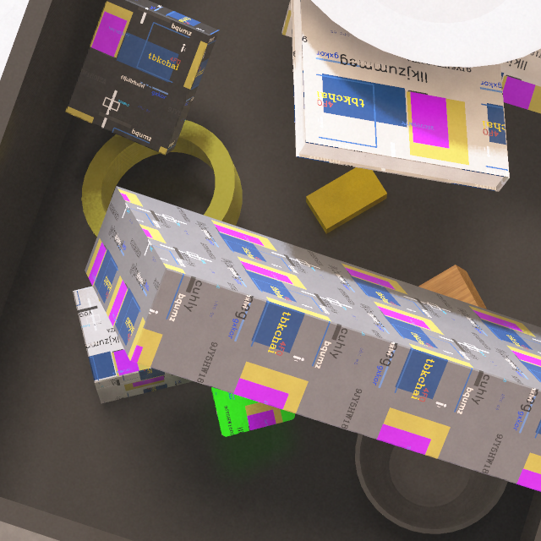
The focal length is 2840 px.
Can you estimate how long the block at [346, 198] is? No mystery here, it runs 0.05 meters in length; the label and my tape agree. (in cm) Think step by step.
Actual size: about 5.0 cm (your figure)
No estimate is needed, so the answer is 5.0 cm.
